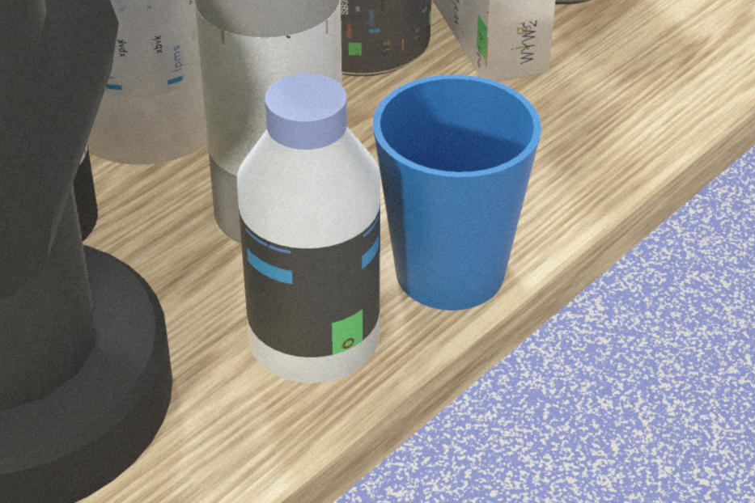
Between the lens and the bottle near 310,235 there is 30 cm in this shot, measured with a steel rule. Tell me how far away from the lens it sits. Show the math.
Distance = 30.0 cm, as given
There's nothing to calculate: the depth is 30.0 cm.
